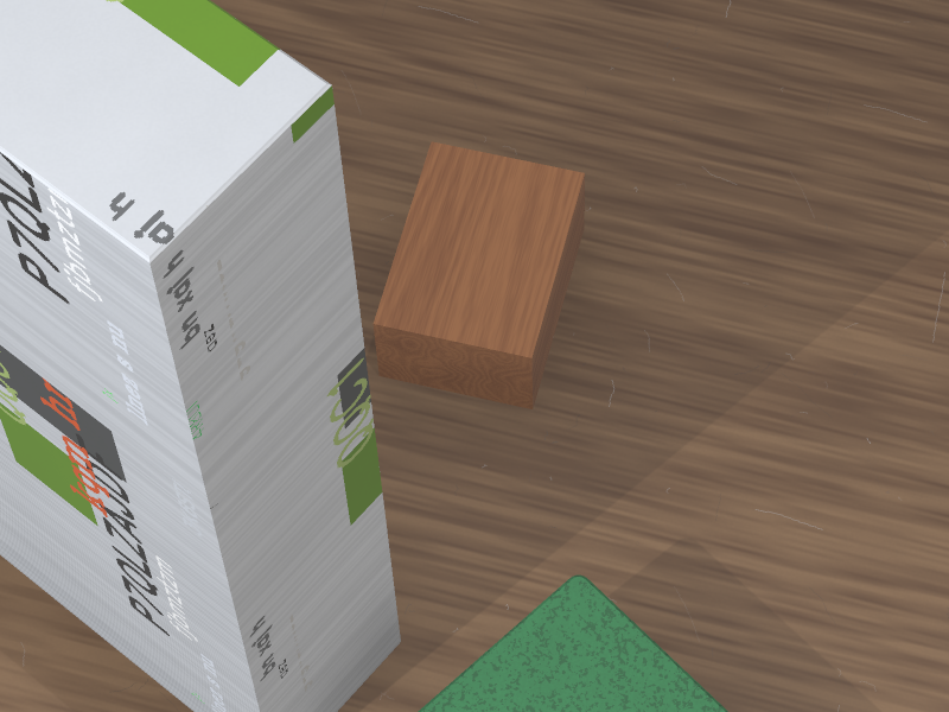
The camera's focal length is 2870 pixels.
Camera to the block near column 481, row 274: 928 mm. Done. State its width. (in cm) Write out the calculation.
Depth ≈ 92.8 cm, as given
Edge pixels: (396, 250), (564, 298)
Size in pixels = √((564 − 396)² + (298 − 250)²) = 175 px
Actual size = depth × size in pixels / focal length = 92.8 × 175 / 2870 = 5.7 cm
